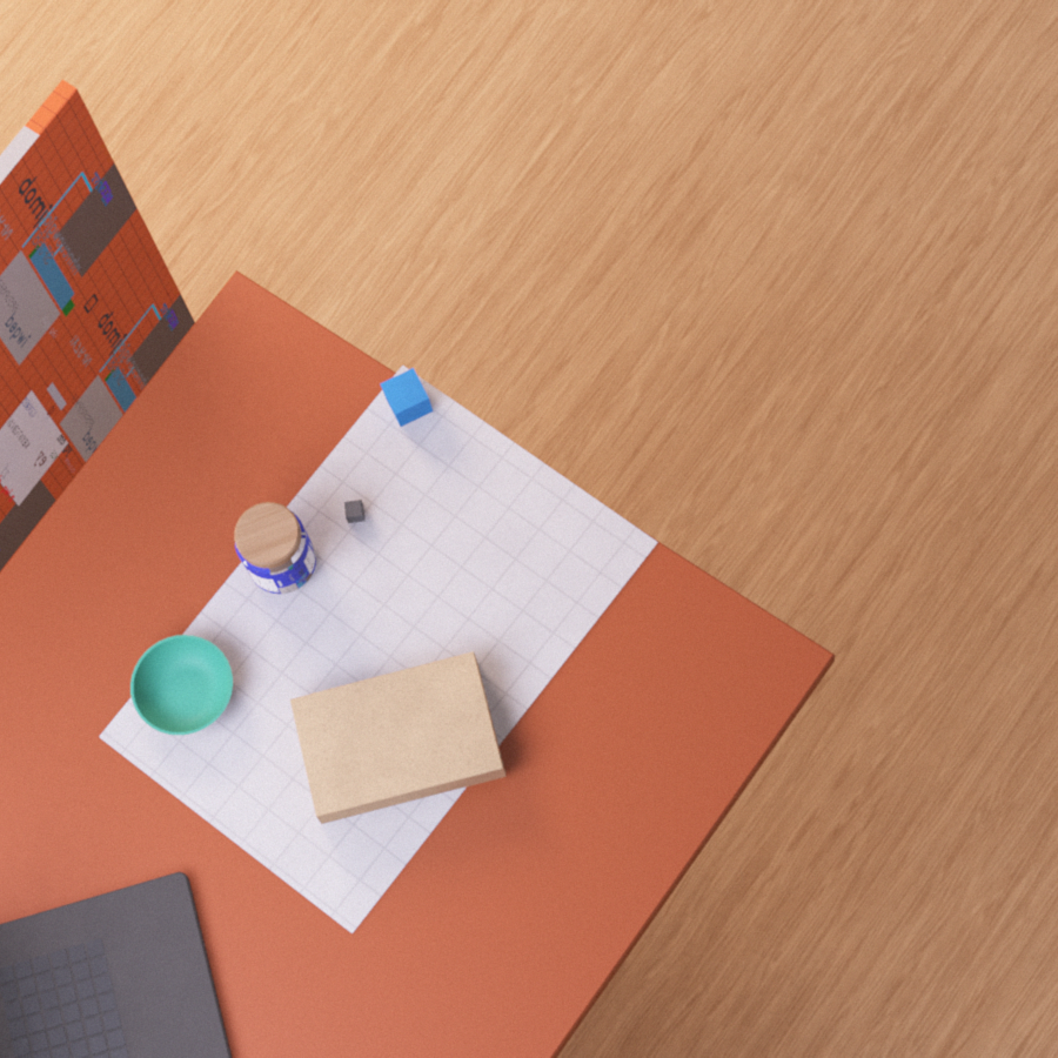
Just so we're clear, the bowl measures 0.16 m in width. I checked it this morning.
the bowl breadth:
0.16 m.
